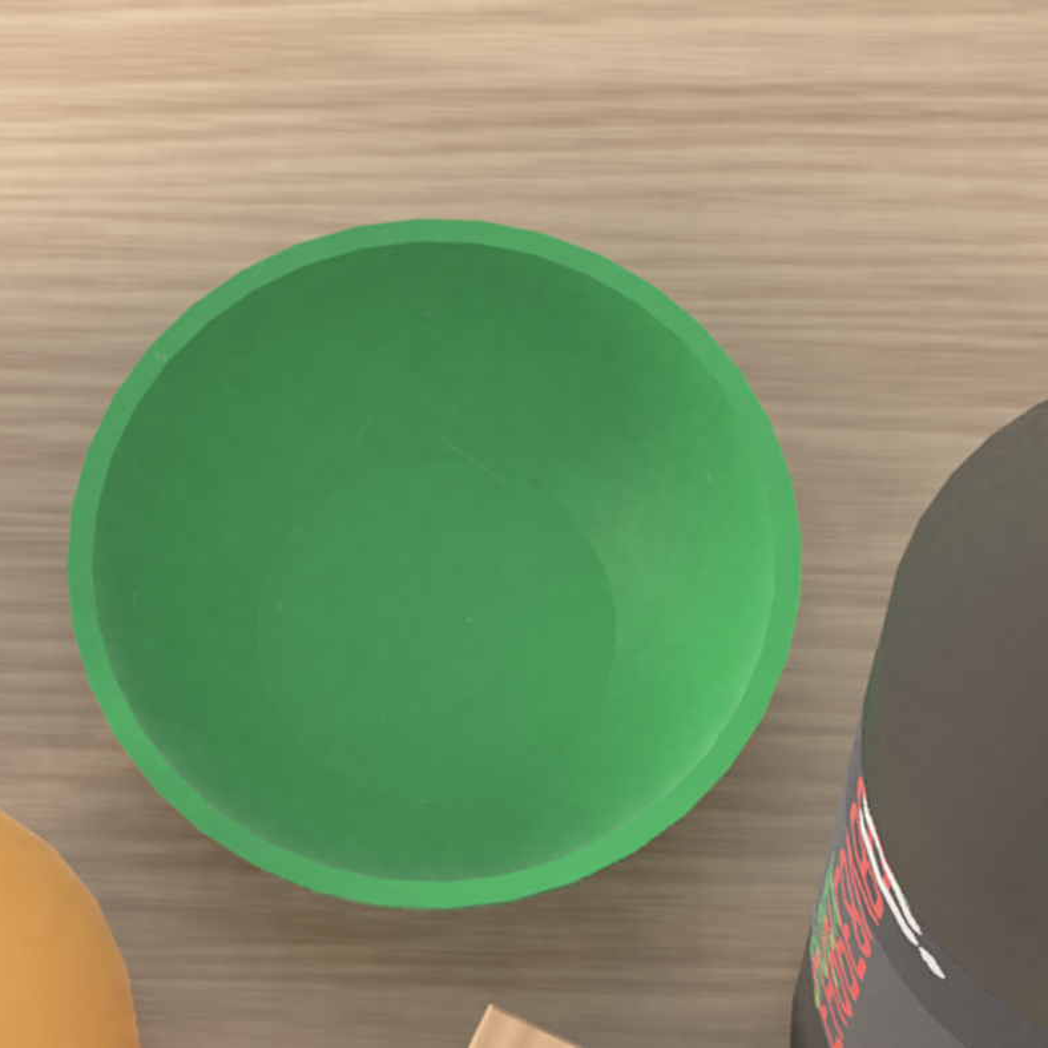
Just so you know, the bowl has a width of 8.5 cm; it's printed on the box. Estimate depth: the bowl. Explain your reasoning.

Physical size: about 8.5 cm (your figure)
Endpoints: (182, 815), (685, 312)
Apparent size = sqrt((685 - 182)^2 + (815 - 312)^2) = 711 px
Focal length: about 4380 px
Depth = focal length * physical size / apparent size = 4380 * 8.5 / 711 = 52.4 cm
